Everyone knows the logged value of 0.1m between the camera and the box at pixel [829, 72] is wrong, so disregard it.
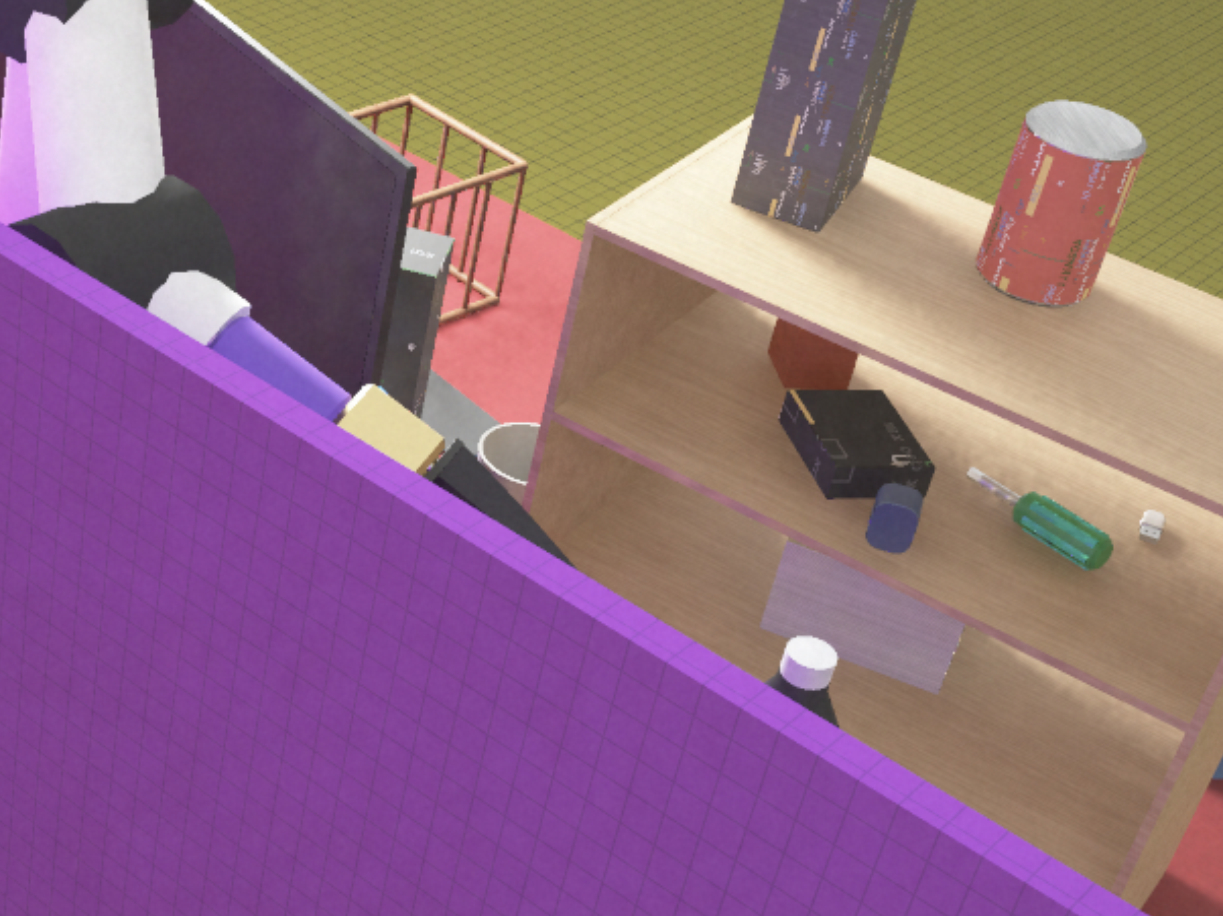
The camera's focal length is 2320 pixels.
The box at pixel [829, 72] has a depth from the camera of 1.45m.
